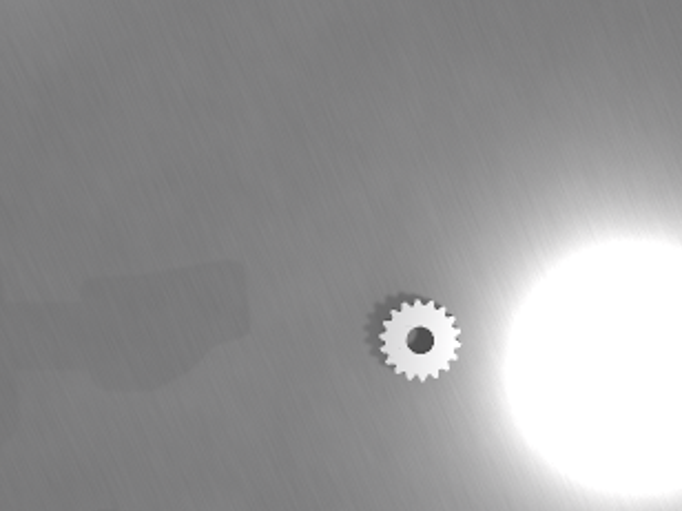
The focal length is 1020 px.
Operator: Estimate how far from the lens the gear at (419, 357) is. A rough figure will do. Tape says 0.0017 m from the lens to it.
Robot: Roughly 0.34 m. The 0.0017 m figure must have the wrong number or unit.
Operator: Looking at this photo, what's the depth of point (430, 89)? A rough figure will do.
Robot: 0.36 m
